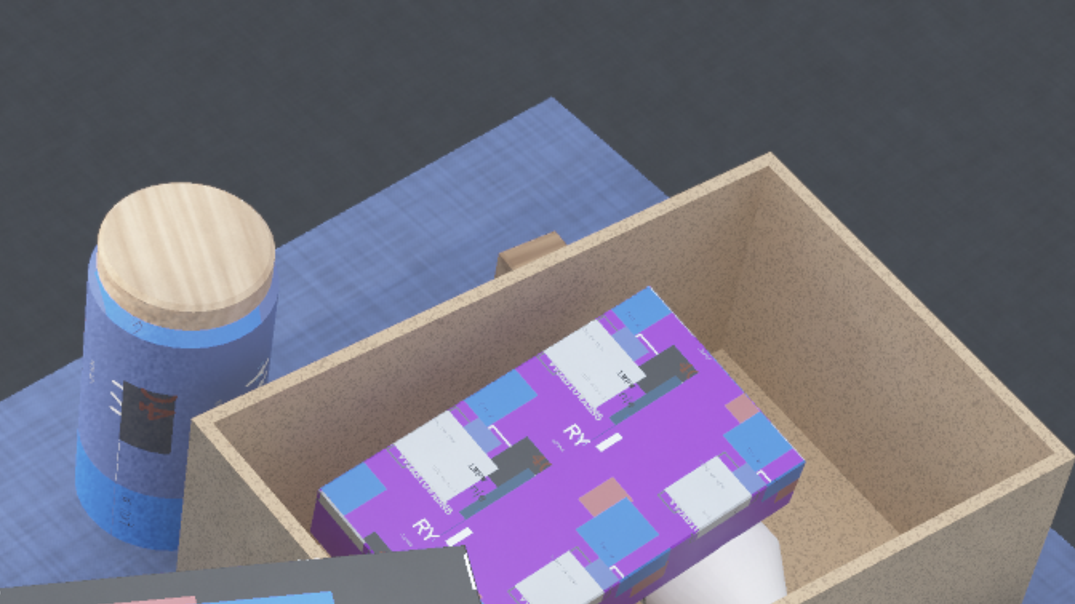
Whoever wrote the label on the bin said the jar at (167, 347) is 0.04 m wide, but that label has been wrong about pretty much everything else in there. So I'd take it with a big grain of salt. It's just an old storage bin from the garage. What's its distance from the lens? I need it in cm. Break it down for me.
True size ~ 7.5 cm
Opposite edges: (83, 360), (268, 373)
Size in the image = sqrt((268 - 83)**2 + (373 - 360)**2) = 185 px
Focal length ~ 3950 px
Depth = focal length * true size / size in the image = 3950 * 7.5 / 185 = 160.1 cm
